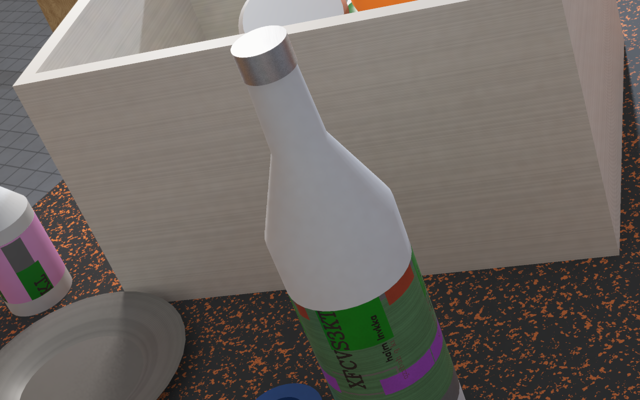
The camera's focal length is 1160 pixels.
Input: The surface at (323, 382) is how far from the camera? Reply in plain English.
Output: The surface at (323, 382) is at a depth of 81.9 centimetres.
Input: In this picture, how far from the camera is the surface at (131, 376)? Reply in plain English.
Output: The depth of the surface at (131, 376) is 88.7 centimetres.
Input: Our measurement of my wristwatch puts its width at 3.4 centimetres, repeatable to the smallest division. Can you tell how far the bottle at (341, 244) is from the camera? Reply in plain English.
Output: The distance between the lens and the bottle at (341, 244) is 61.4 centimetres.
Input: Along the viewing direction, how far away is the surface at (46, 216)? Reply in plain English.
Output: Measured from the camera, the surface at (46, 216) is 113.5 centimetres away.
